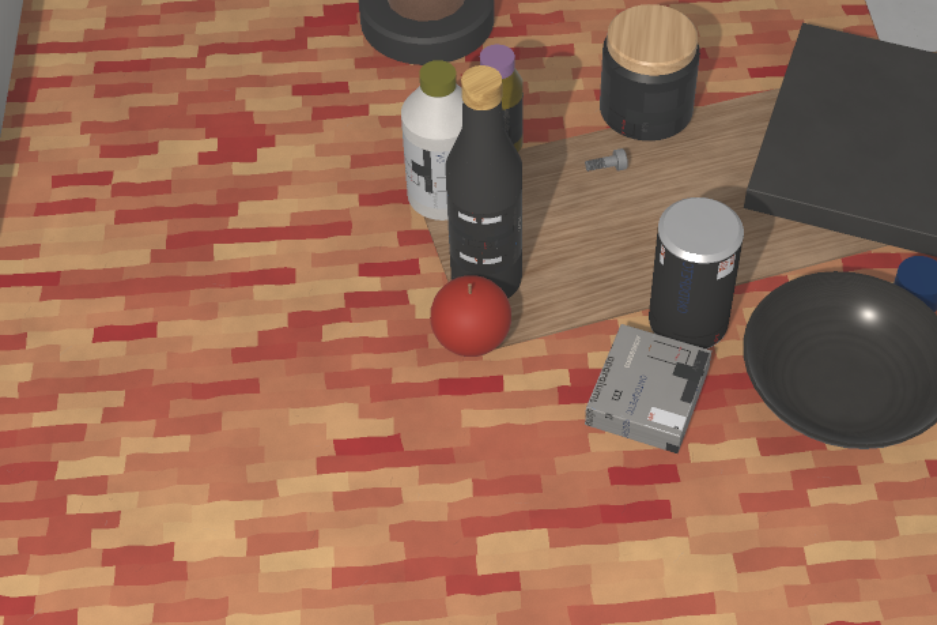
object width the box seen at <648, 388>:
7.8 cm
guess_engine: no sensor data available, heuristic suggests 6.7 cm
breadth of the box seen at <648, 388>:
7.8 cm
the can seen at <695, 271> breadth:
6.4 cm
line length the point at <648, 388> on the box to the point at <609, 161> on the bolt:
25.1 cm
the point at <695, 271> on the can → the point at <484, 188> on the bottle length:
17.3 cm
